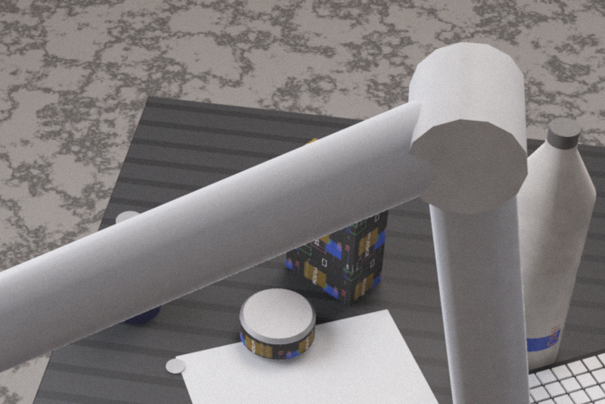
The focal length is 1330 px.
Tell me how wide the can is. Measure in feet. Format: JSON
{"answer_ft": 0.3}
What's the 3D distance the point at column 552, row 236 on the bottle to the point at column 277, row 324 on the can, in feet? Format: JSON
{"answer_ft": 1.1}
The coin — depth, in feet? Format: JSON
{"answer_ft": 4.8}
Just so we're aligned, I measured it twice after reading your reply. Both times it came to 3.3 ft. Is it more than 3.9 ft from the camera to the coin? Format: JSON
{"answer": false}
